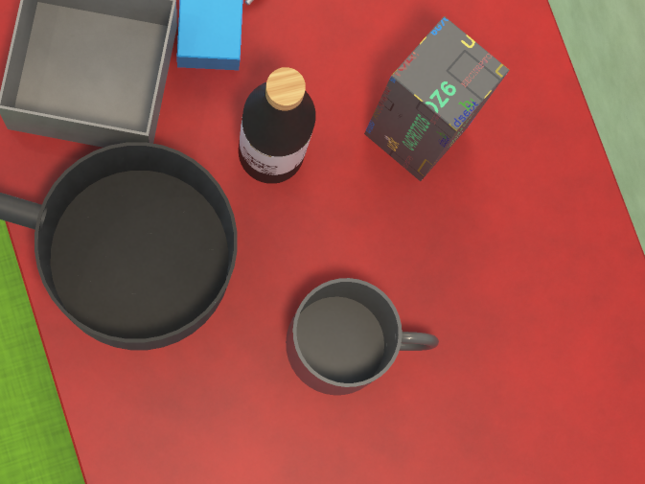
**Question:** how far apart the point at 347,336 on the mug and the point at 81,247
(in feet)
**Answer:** 0.8 feet

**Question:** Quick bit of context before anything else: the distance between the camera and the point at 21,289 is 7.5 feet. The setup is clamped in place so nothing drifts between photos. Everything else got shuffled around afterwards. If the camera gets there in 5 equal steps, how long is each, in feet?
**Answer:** 1.5 feet

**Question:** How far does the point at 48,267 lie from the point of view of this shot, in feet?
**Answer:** 4.5 feet

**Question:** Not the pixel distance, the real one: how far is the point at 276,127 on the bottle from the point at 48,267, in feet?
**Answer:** 0.8 feet

